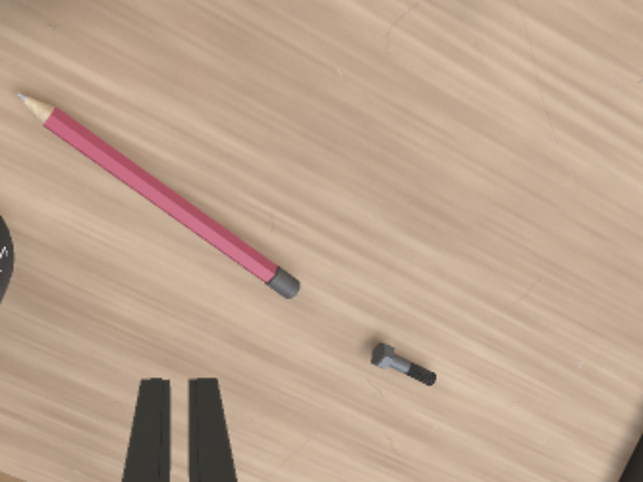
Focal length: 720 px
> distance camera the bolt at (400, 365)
~30.4 cm
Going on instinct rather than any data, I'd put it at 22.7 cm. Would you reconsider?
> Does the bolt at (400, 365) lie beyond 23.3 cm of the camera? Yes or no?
yes
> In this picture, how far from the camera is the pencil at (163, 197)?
~25.2 cm
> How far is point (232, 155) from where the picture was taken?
~25.9 cm
